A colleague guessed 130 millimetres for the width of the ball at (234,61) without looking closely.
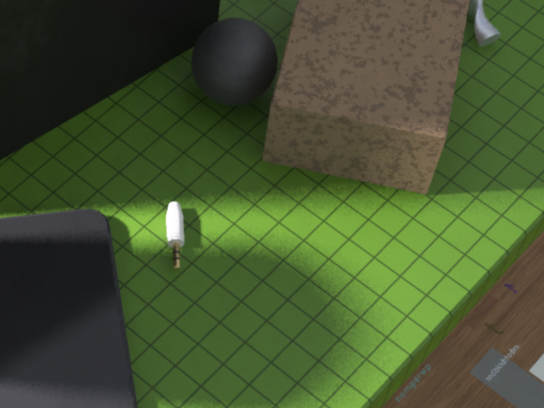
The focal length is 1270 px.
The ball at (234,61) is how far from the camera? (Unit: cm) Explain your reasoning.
True size ≈ 4.2 cm
Opposite edges: (191, 61), (277, 61)
Size in the image = 277 - 191 = 86 px
Depth = focal length × true size / size in the image = 1270 × 4.2 / 86 = 62.0 cm
